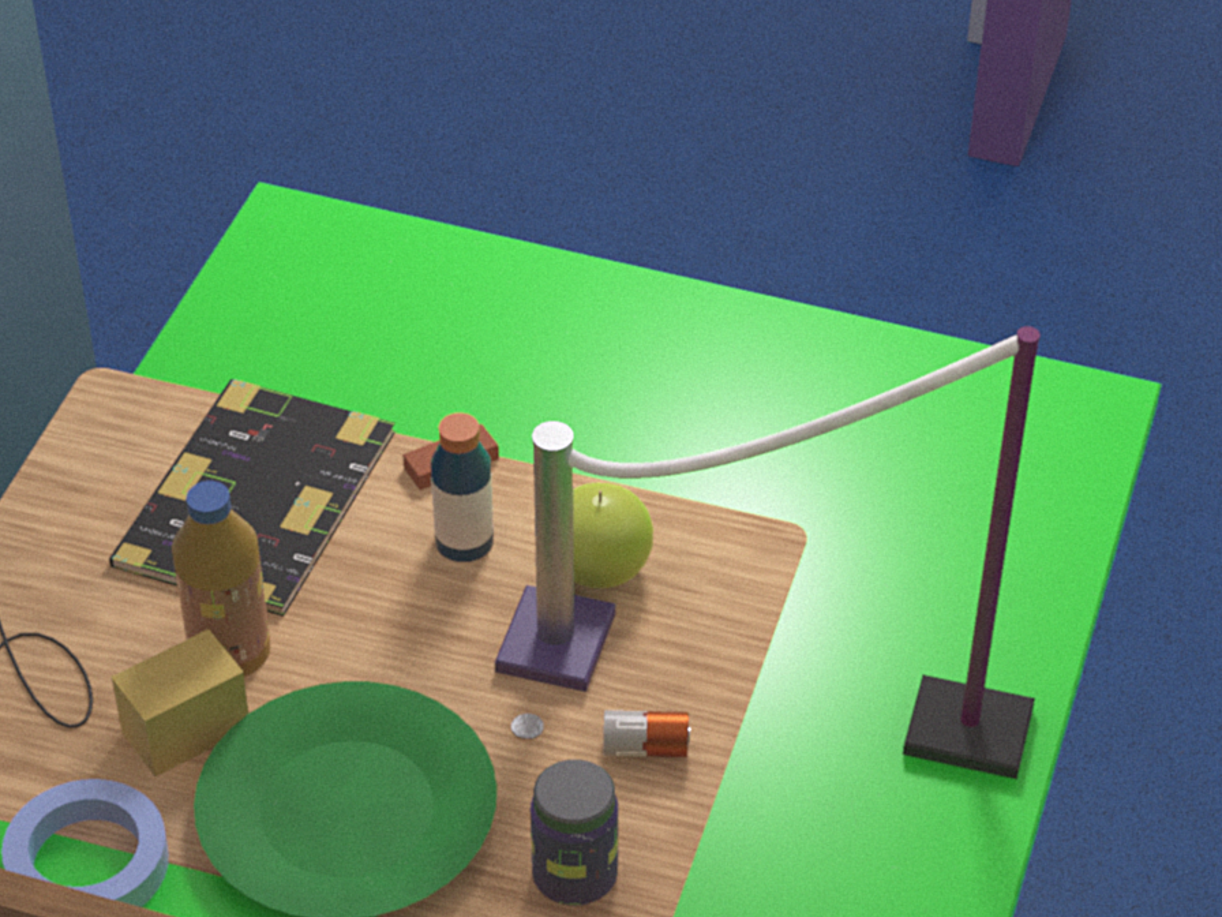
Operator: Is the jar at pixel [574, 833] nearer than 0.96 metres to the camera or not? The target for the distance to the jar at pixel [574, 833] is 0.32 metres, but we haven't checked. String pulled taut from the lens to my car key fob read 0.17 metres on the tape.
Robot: no
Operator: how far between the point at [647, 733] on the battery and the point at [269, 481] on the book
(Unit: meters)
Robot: 0.4
